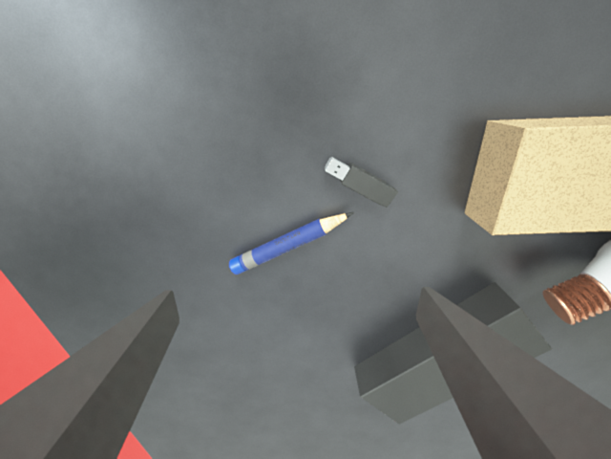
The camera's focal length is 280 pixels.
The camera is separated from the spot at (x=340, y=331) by 233mm.
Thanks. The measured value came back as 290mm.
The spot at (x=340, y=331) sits 290mm from the camera.
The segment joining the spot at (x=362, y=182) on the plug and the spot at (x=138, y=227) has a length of 183mm.
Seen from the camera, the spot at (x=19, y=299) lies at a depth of 1352mm.
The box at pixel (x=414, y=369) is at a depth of 264mm.
